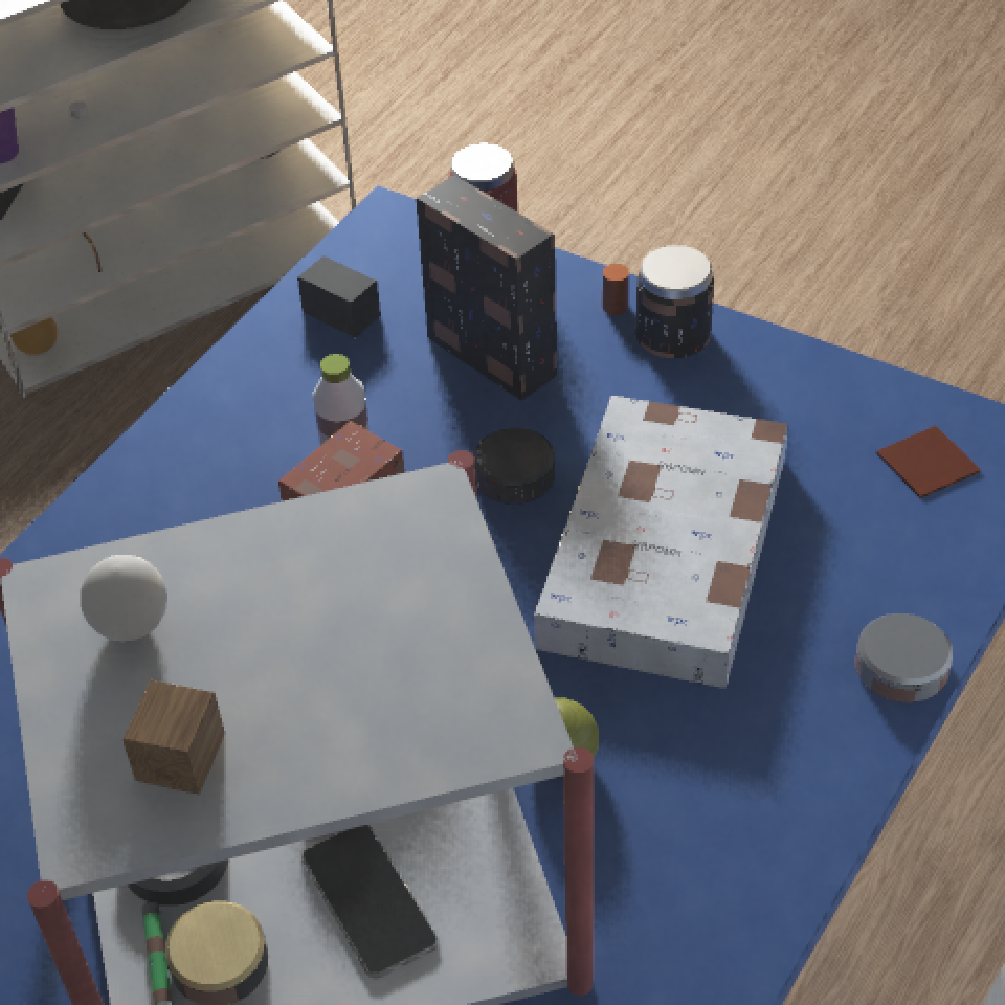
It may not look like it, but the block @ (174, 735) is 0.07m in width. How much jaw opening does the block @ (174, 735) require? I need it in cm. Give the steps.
Physical size = 7.0 cm (your figure)
There's nothing to calculate: the width is 7.0 cm.
